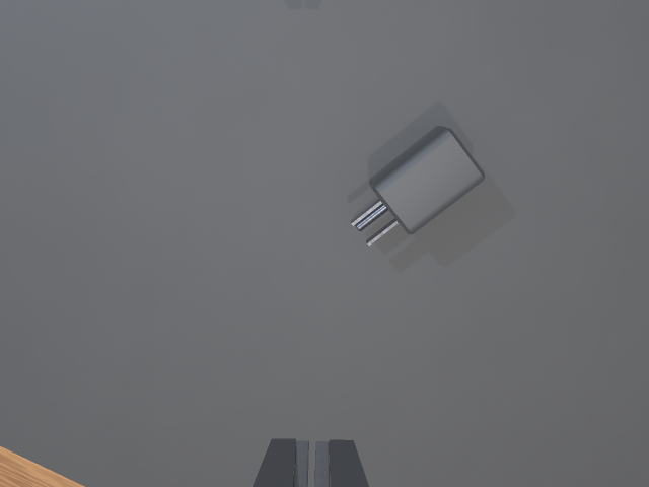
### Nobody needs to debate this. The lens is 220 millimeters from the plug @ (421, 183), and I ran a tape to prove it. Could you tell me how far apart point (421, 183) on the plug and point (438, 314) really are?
72 millimeters

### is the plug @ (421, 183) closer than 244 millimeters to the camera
yep

